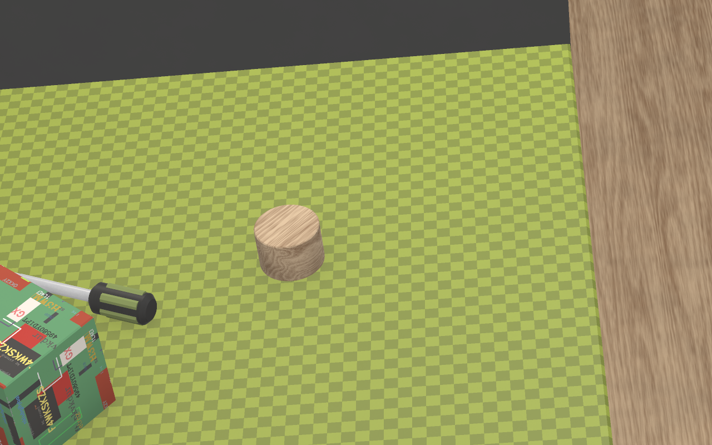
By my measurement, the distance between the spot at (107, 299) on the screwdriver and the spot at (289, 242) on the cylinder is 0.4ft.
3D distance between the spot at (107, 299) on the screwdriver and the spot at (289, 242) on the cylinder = 0.4ft
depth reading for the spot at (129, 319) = 4.3ft
